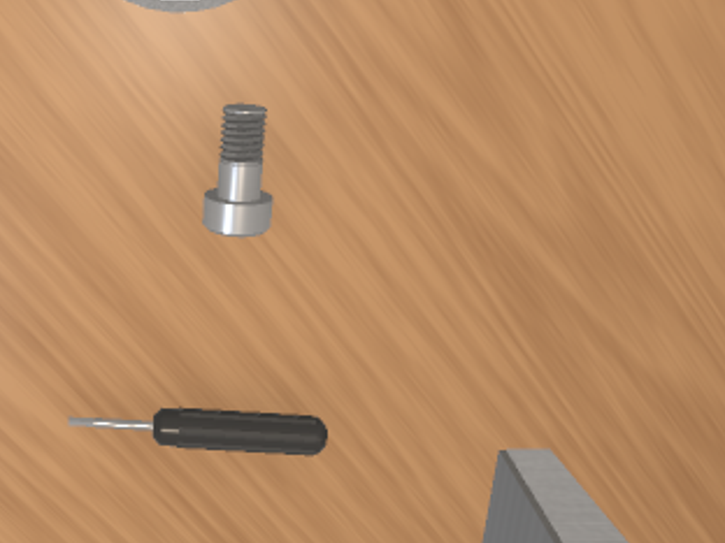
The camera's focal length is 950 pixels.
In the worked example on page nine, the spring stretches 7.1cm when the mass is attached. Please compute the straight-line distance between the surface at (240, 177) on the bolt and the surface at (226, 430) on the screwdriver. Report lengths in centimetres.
10.4 centimetres.
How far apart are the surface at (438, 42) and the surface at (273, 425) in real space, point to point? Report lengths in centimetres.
15.6 centimetres.
